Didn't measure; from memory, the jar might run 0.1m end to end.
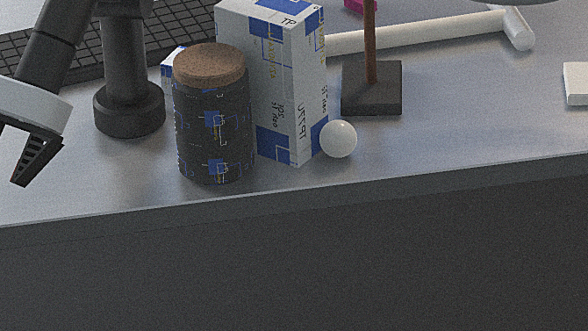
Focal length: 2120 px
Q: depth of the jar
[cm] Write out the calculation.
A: True size ≈ 14.5 cm
Endpoints: (207, 43), (217, 184)
Size in pixels = √((217 - 207)² + (184 - 43)²) = 141 px
Depth = focal length × true size / size in pixels = 2120 × 14.5 / 141 = 218.0 cm
